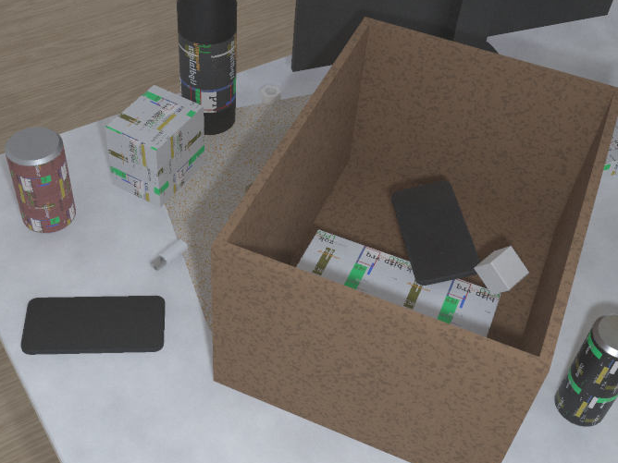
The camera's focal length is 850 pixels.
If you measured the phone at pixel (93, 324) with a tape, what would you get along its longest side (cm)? 15.4 centimetres
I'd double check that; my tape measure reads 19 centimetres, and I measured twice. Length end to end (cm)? 19 centimetres
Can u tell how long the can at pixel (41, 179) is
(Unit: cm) 16.2 centimetres
